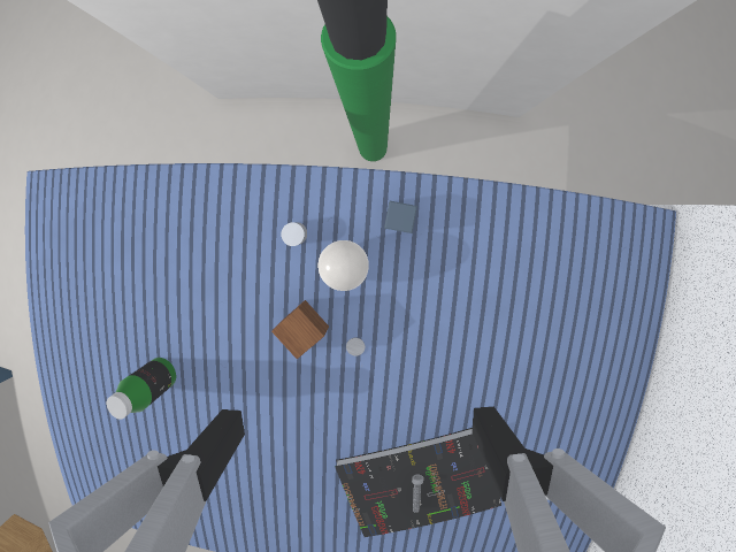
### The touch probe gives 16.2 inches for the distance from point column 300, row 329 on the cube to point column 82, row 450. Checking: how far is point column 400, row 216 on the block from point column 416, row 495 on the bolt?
11.9 inches

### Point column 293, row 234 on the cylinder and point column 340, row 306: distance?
3.4 inches

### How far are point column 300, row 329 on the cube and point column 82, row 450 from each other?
16.2 inches

